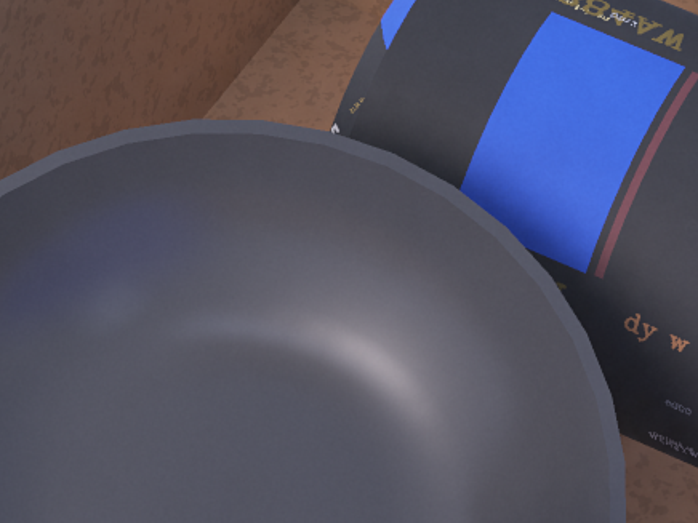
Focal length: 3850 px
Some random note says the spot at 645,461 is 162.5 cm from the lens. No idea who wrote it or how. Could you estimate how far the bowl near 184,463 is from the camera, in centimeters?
76.1cm

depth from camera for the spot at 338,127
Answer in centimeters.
77.7cm

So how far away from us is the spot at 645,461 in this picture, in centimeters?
88.2cm

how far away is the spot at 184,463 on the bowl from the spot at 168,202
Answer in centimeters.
5.1cm

